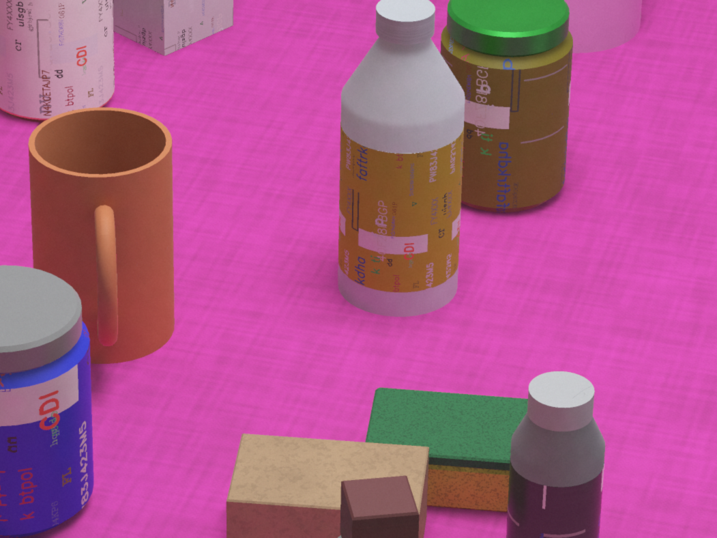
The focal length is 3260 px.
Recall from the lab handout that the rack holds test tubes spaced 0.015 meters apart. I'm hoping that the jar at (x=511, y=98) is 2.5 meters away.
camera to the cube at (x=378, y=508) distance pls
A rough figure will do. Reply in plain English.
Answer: The camera is separated from the cube at (x=378, y=508) by 1.3 meters.
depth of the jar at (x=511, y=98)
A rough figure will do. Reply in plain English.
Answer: The scene depth at the jar at (x=511, y=98) is 1.8 meters.
